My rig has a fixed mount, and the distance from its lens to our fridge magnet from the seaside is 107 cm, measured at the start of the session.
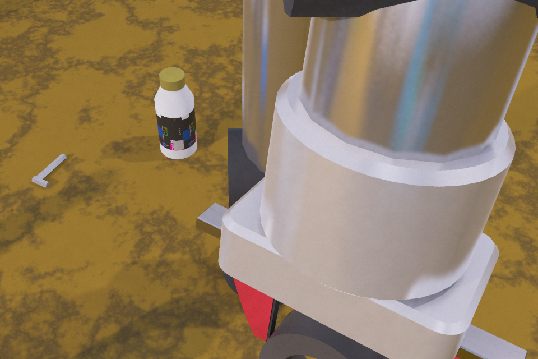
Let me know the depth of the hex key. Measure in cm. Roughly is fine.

76 cm.

